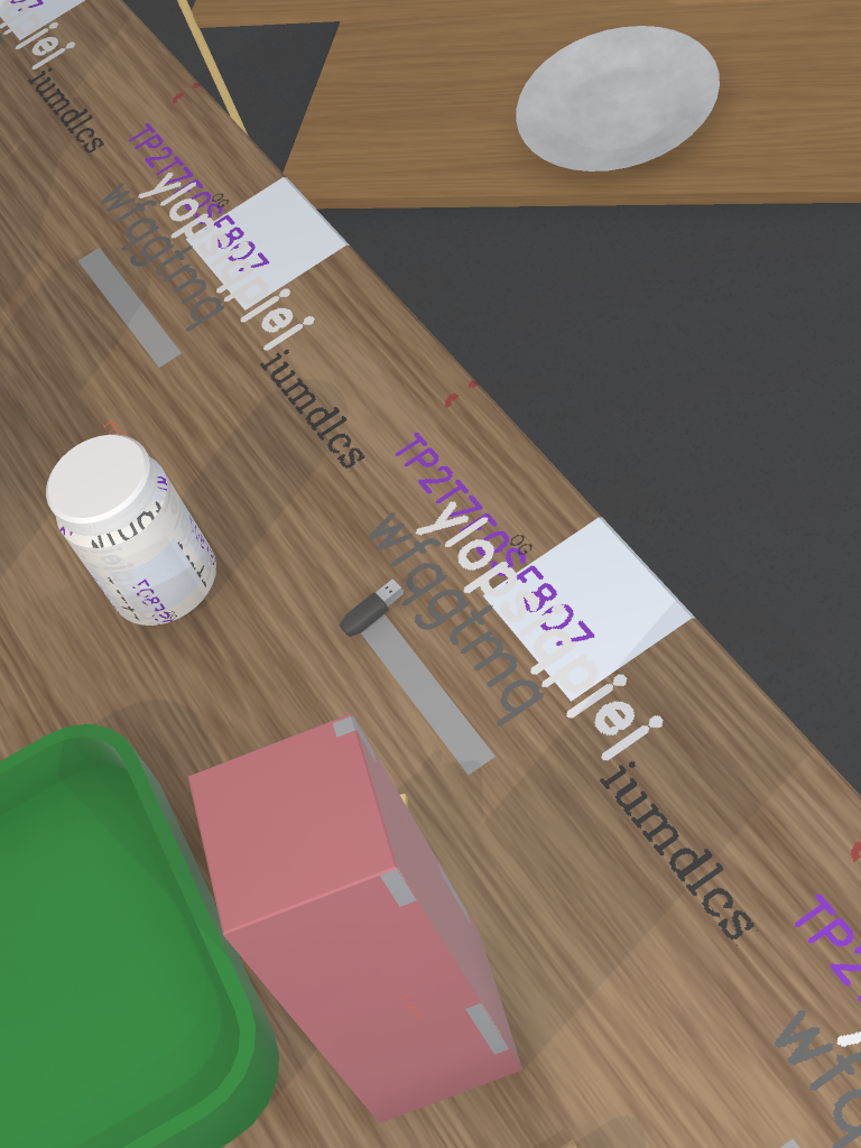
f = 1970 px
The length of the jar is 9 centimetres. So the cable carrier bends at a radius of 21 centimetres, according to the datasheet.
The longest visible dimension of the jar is 9 centimetres.
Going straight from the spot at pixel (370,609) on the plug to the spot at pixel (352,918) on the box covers 26 centimetres.
